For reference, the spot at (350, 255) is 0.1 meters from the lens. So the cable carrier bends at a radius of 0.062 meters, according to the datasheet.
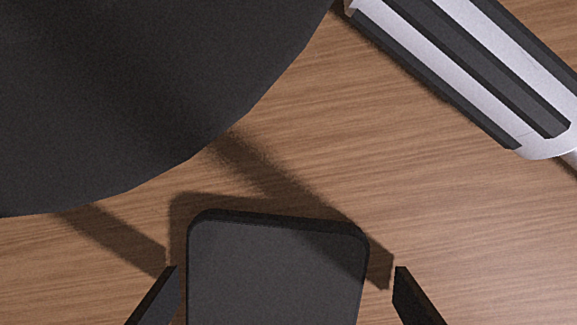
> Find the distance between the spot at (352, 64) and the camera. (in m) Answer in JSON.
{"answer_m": 0.091}
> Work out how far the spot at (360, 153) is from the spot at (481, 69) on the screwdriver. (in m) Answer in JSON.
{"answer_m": 0.043}
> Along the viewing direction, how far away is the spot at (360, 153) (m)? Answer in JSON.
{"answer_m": 0.099}
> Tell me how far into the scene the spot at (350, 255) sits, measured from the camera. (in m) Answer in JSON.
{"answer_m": 0.1}
